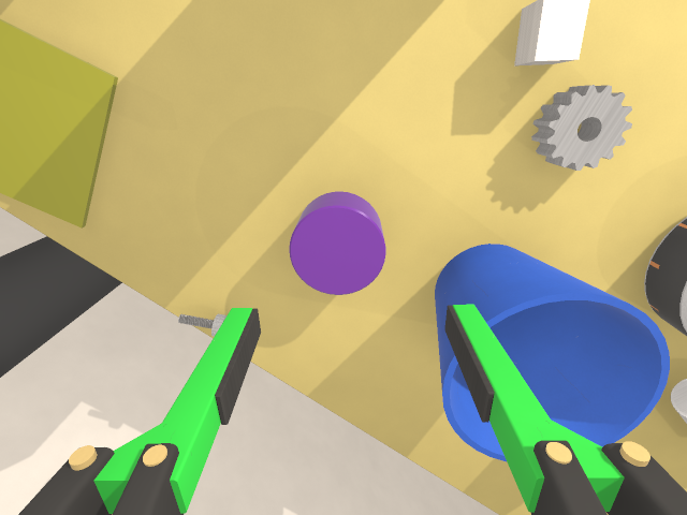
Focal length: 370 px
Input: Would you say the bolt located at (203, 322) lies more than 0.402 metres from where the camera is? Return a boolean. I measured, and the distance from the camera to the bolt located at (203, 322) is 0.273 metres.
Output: false
